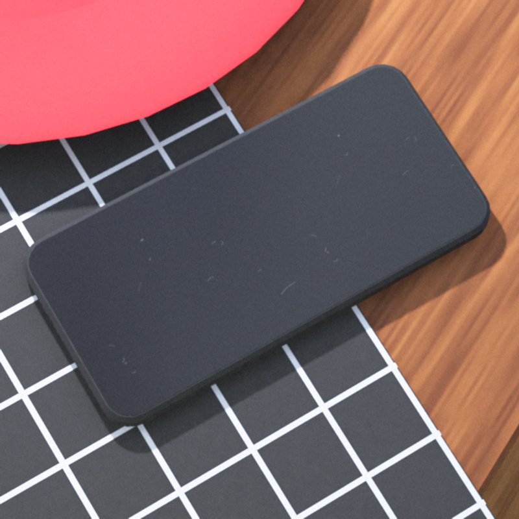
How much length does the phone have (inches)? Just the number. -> 5.9
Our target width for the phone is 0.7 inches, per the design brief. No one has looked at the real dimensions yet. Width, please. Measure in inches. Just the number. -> 2.9
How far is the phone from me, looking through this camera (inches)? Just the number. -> 23.8
